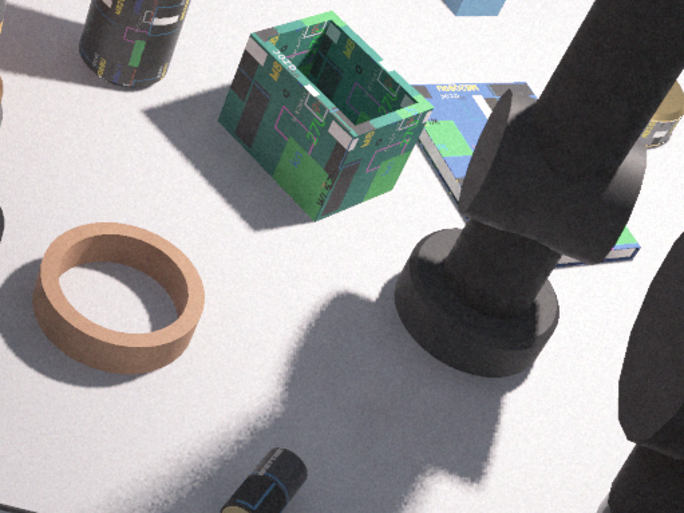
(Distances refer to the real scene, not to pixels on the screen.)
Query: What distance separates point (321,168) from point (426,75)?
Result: ~8 inches
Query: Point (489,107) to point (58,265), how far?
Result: ~16 inches
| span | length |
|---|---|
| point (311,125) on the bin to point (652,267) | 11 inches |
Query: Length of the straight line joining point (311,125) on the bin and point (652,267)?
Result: 11 inches
